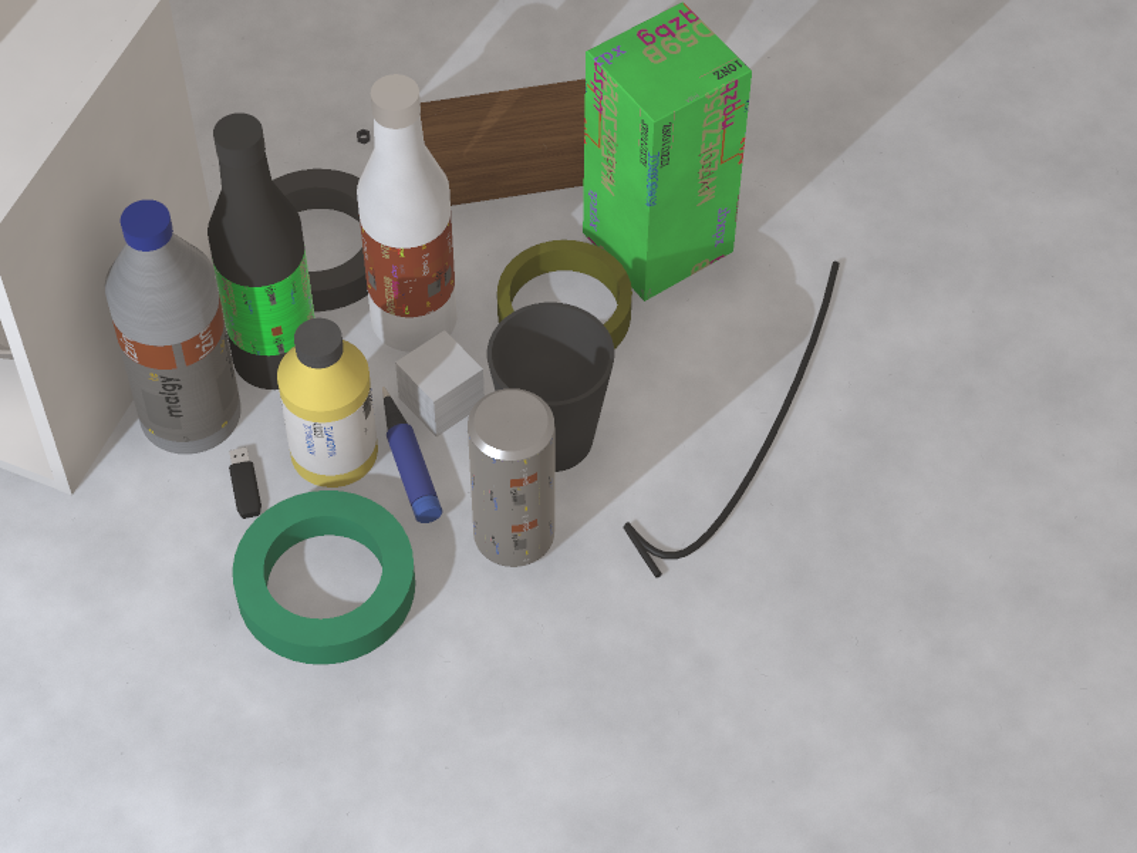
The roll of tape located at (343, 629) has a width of 0.4 feet.
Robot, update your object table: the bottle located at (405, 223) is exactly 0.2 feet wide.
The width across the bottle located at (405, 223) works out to 0.2 feet.
